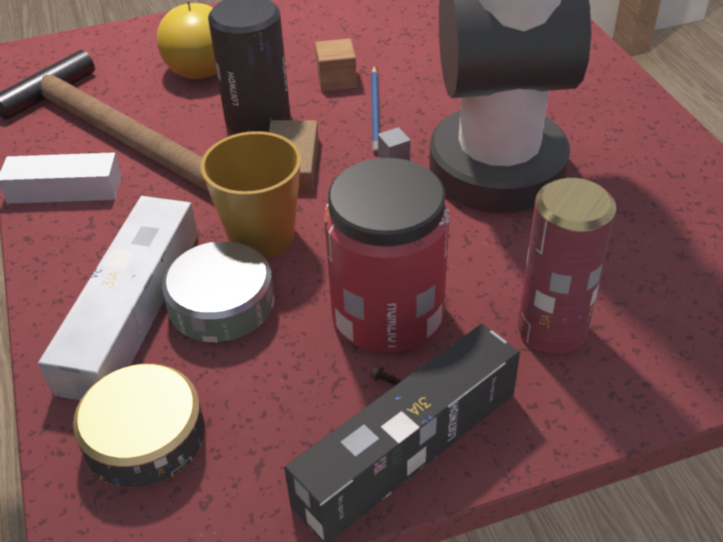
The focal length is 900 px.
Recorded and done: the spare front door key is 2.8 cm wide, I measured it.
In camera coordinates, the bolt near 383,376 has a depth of 65.7 cm.
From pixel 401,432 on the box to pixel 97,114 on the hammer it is 49.1 cm.
